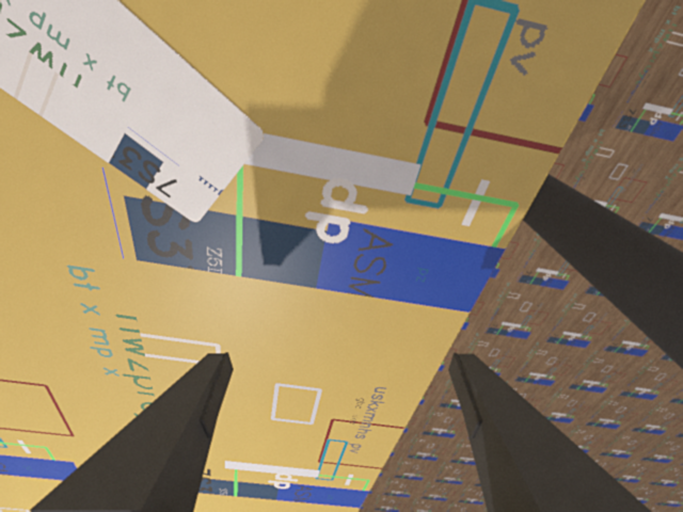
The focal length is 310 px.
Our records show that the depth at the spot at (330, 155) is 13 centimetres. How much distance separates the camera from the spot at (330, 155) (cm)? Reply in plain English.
Along the camera's viewing axis, the spot at (330, 155) is 13 centimetres out.

